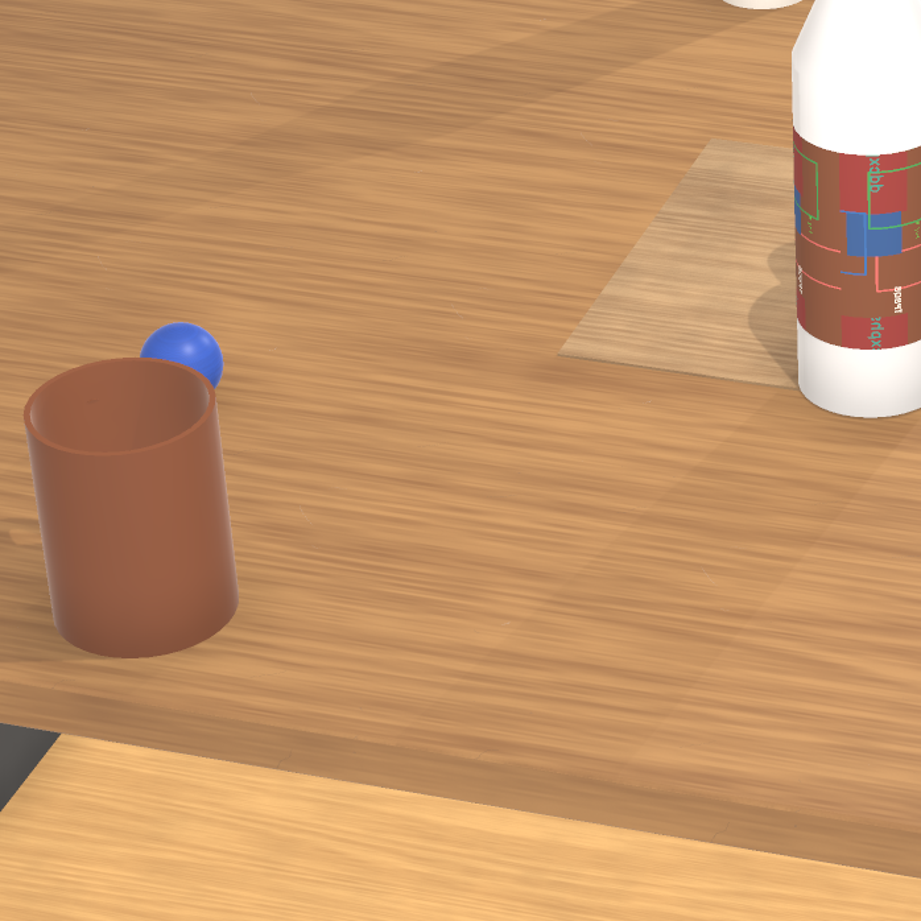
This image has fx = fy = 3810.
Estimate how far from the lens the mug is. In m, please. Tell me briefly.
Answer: Depth: 1.73 m.
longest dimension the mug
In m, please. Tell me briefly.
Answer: Around 0.14 m long.
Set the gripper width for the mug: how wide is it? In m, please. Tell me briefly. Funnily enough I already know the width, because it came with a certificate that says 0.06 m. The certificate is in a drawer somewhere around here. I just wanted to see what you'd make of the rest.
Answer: 0.06 m
